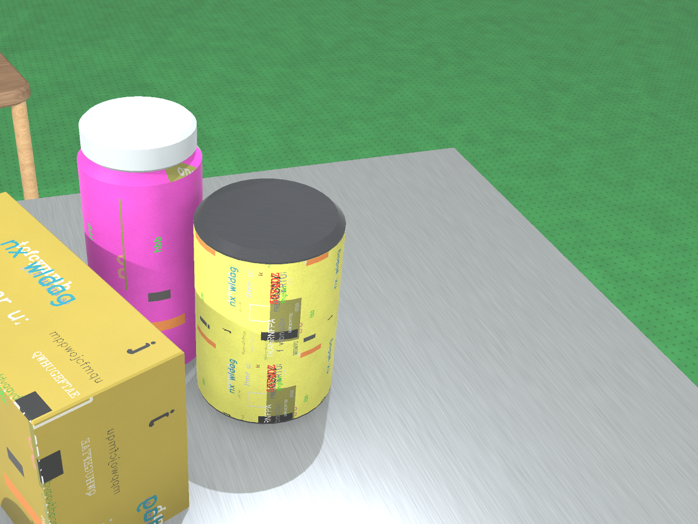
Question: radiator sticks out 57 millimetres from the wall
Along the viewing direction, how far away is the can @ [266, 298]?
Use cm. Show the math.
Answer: Real size: about 7.1 cm
Edge pixels: (195, 301), (338, 301)
Size in pixels = 338 - 195 = 143 px
Focal length: about 890 px
Distance = focal length * real size / size in pixels = 890 * 7.1 / 143 = 44.2 cm
